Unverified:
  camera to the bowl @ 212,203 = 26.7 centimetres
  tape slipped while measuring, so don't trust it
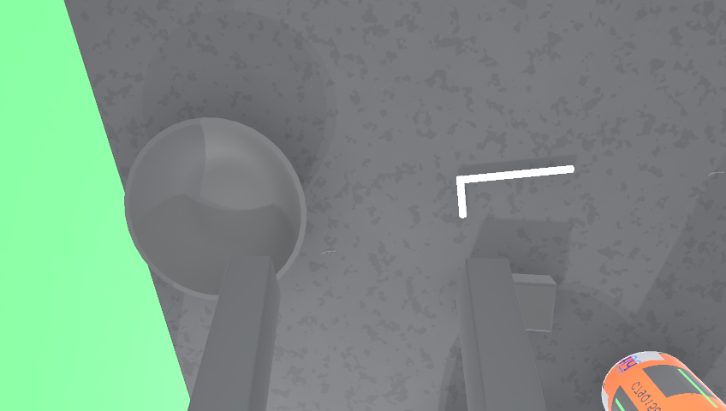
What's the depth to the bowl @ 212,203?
31.9 centimetres.
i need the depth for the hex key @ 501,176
30.2 centimetres.
